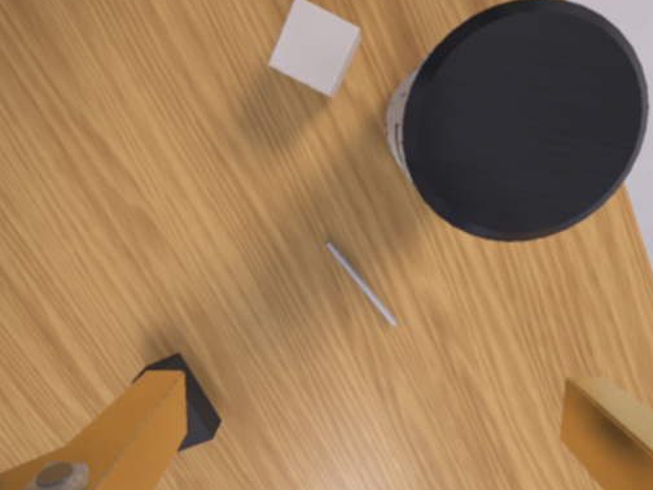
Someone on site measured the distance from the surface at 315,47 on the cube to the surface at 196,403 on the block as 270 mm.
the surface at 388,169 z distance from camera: 274 mm
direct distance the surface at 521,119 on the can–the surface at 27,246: 347 mm
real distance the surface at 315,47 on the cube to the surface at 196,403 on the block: 270 mm
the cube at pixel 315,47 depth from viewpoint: 221 mm
